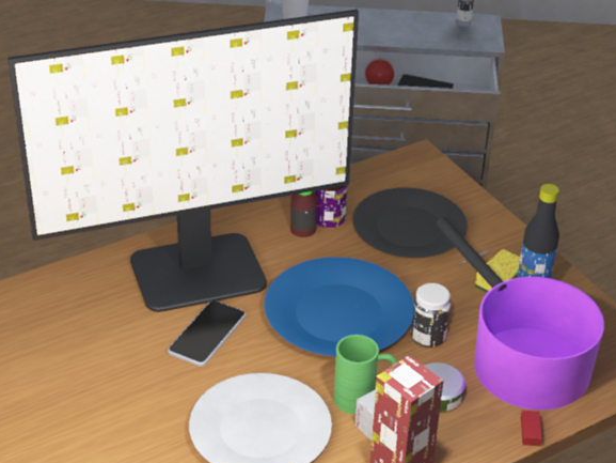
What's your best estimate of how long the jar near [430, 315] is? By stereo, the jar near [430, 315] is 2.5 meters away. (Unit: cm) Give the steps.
Depth ~ 250.0 cm, as given
Opposite edges: (427, 347), (434, 284)
Apparent size = sqrt((434 - 427)**2 + (347 - 284)**2) = 63 px
Focal length ~ 1310 px
Actual size = depth * apparent size / focal length = 250.0 * 63 / 1310 = 12.0 cm
